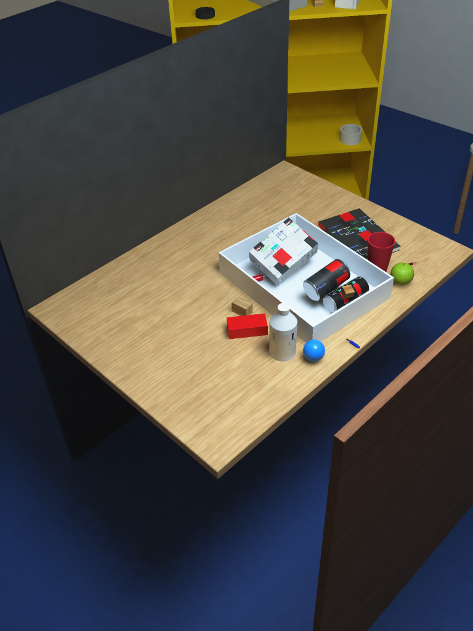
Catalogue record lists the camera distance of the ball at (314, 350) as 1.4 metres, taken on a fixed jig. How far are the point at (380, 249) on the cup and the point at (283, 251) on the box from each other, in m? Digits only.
0.22
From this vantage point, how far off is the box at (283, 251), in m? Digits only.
1.58
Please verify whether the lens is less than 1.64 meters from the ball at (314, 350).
yes
